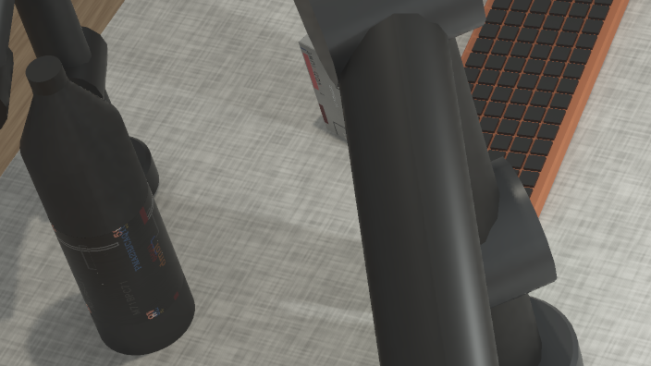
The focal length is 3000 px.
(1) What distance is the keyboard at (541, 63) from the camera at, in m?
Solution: 2.72 m
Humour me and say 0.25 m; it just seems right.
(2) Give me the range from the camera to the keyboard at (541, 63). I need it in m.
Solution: 2.72 m
